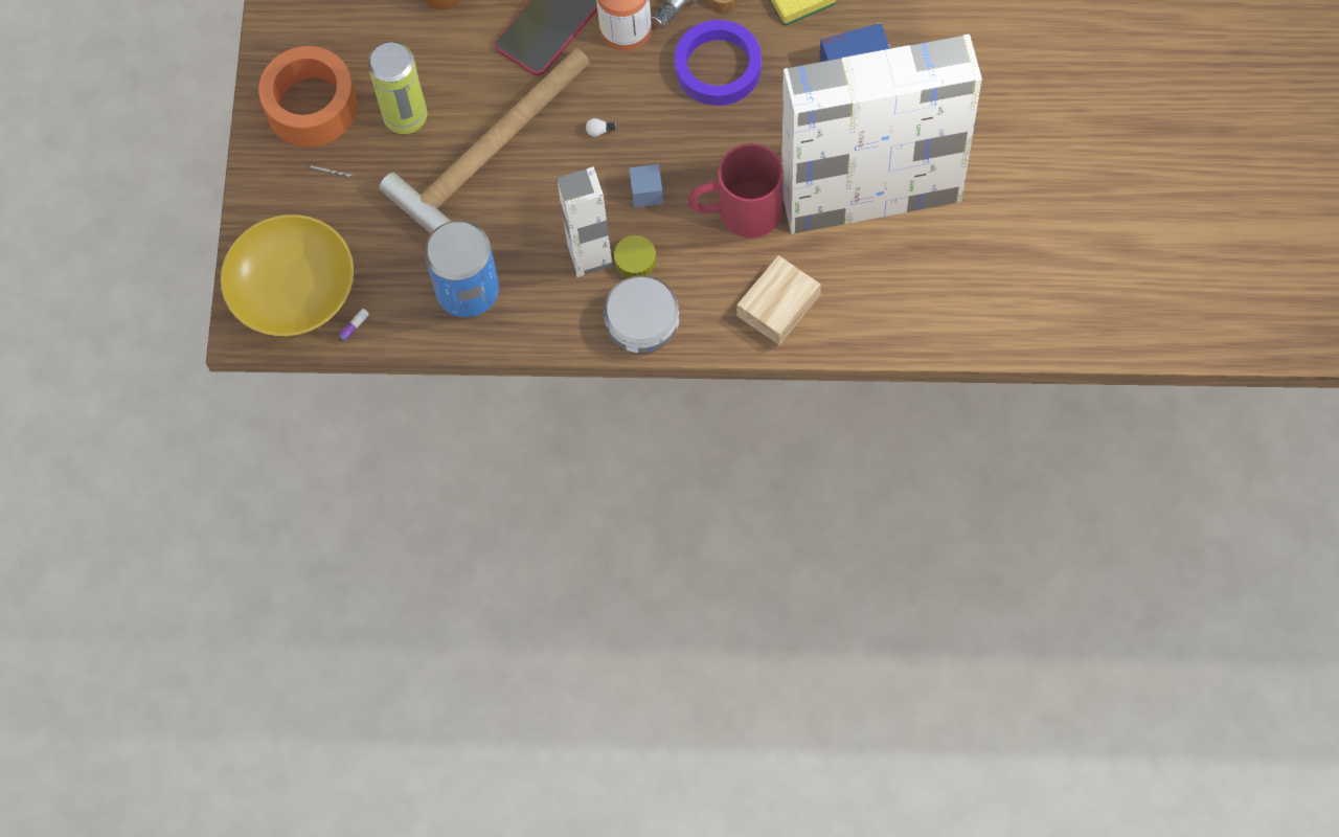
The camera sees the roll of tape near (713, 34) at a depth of 302 cm.
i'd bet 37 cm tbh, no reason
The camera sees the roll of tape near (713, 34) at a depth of 302 cm.
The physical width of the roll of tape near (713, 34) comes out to 10 cm.
